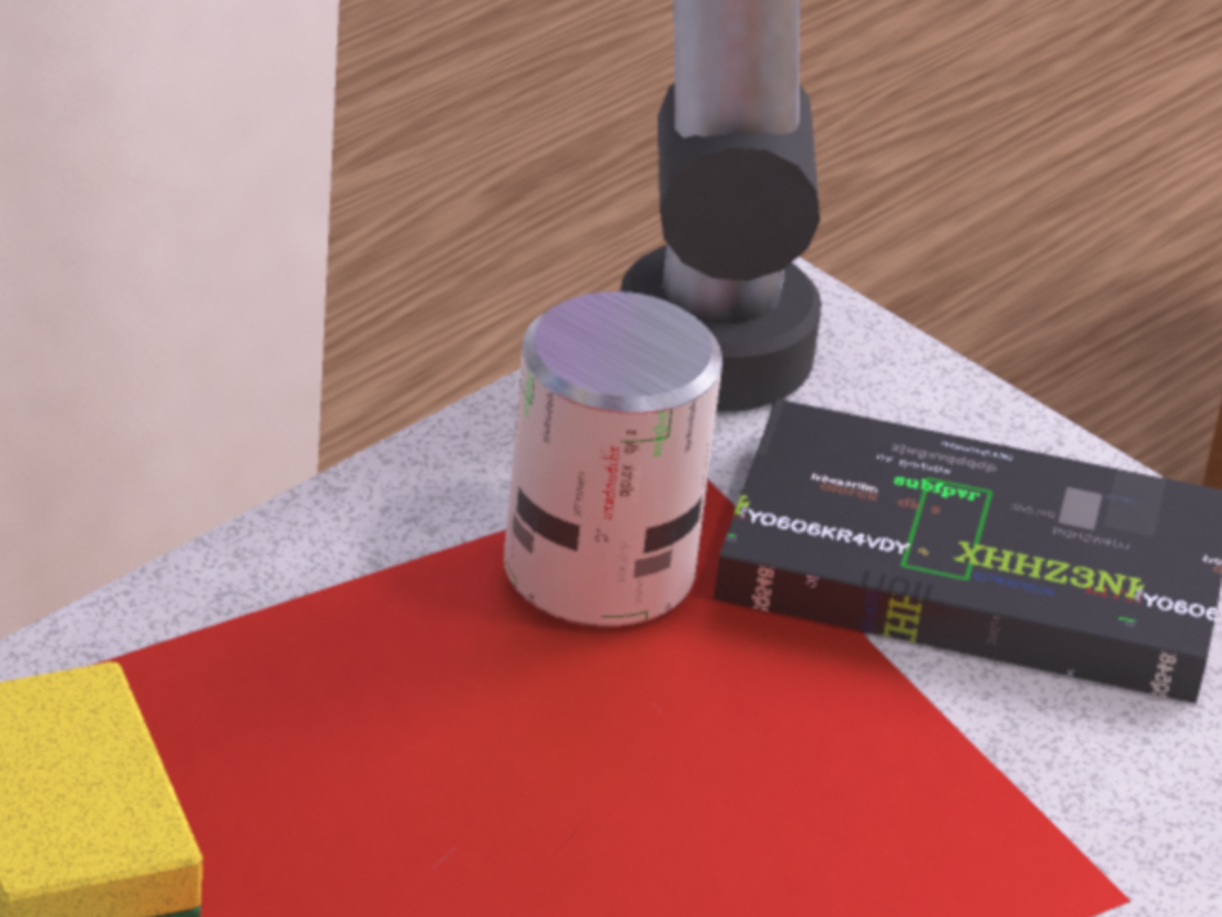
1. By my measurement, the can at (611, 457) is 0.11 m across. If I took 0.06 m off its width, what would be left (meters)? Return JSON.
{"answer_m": 0.05}
